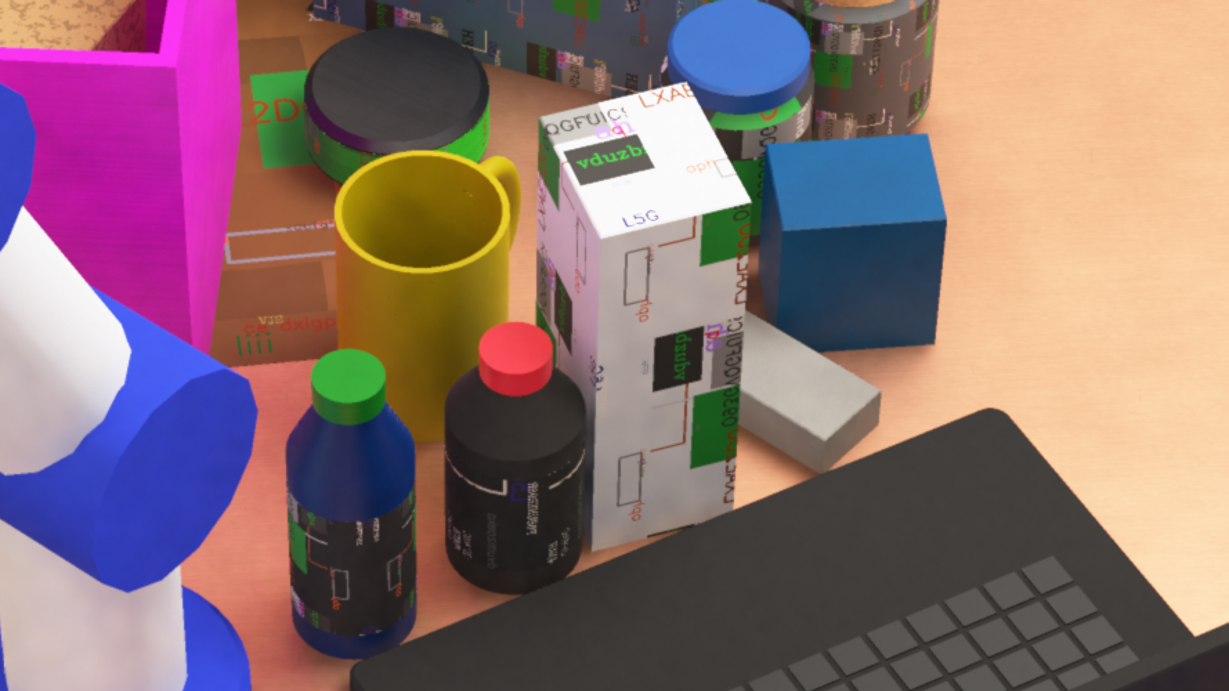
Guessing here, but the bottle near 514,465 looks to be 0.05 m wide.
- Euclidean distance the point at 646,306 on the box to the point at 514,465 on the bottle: 0.09 m.
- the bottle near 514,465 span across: 0.06 m.
